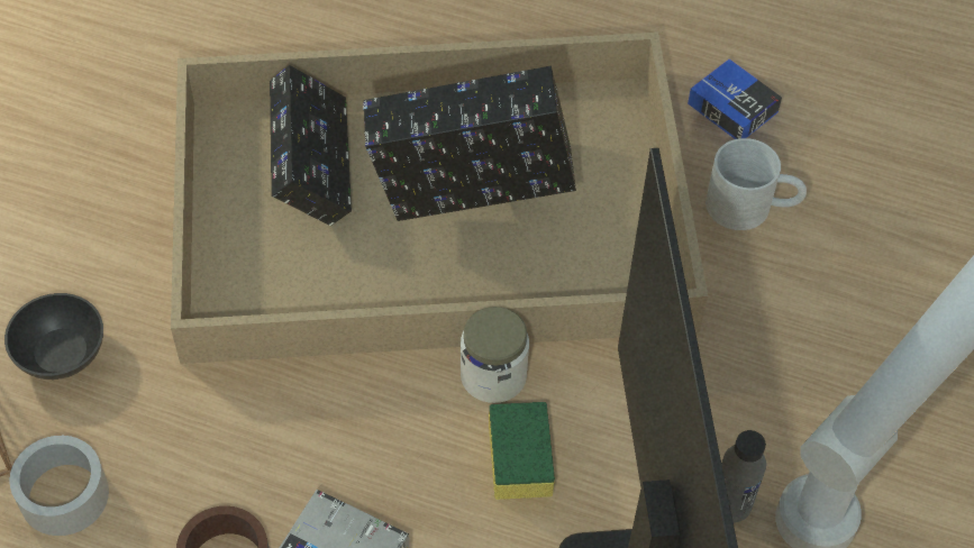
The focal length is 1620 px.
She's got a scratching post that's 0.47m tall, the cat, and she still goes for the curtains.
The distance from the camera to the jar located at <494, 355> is 1.75m.
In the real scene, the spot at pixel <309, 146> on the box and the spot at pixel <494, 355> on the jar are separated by 0.38m, point to point.
